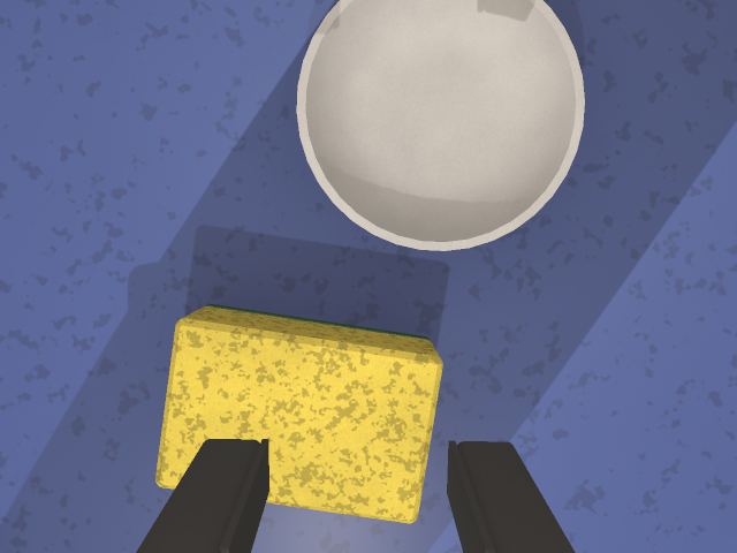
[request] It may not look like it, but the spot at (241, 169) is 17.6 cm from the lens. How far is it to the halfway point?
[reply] 8.8 cm
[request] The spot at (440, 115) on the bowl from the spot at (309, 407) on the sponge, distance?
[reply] 8.4 cm
